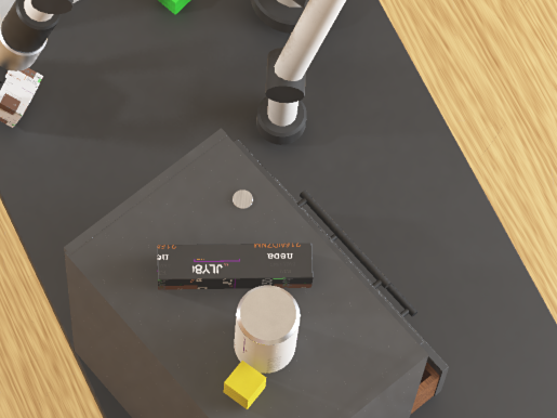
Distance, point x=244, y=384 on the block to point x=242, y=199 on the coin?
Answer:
0.25 meters.
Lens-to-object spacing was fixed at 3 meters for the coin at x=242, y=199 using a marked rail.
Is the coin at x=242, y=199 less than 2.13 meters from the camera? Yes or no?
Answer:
No.
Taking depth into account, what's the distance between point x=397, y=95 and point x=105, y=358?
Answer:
0.62 meters.
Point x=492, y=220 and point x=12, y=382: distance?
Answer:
1 meter.
